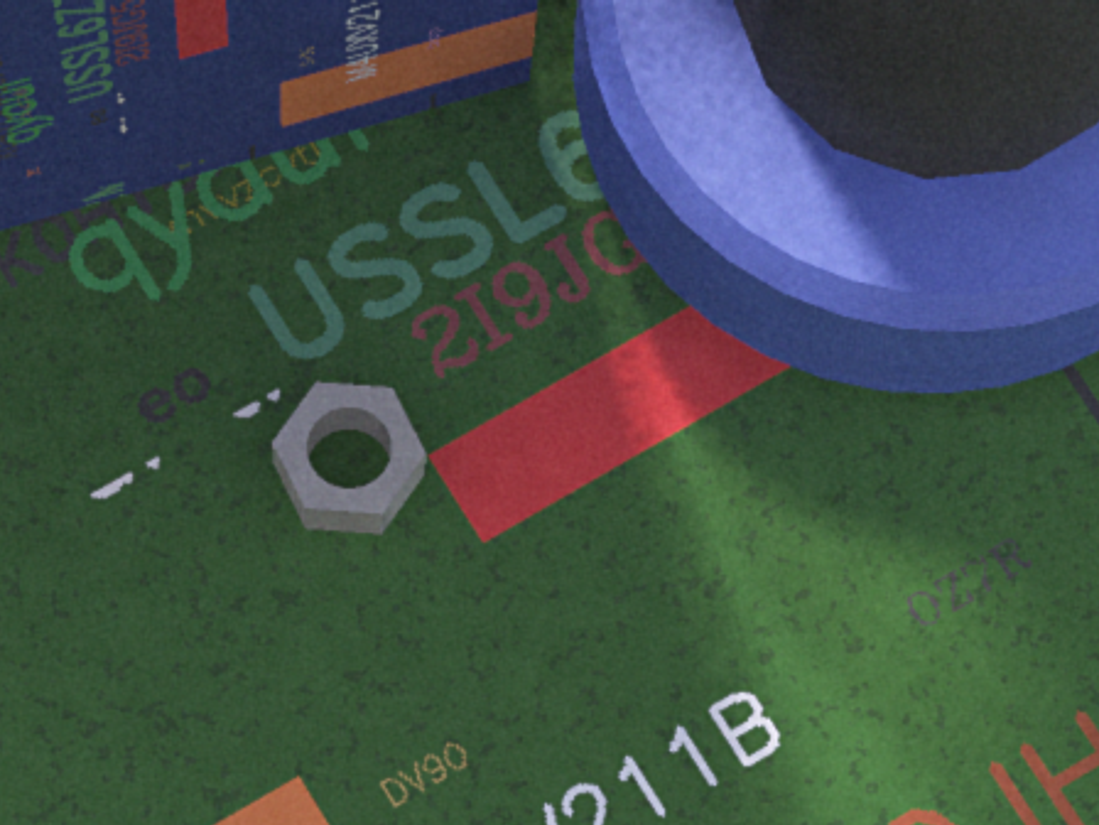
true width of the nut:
0.022 meters
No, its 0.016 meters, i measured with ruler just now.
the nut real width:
0.016 meters
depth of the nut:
0.5 meters
